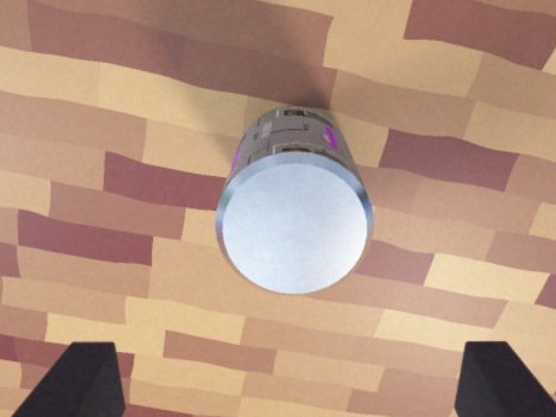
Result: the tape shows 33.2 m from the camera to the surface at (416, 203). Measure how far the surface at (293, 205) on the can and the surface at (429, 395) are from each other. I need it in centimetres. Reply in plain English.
Somewhere around 27.3 centimetres.
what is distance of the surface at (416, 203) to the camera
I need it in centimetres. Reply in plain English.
Roughly 33.2 centimetres. The 33.2 m figure must have the wrong number or unit.
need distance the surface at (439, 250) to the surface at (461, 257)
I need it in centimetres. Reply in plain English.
I'd say 1.8 centimetres.
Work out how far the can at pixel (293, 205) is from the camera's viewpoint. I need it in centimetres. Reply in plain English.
The camera is 21.6 centimetres from the can at pixel (293, 205).
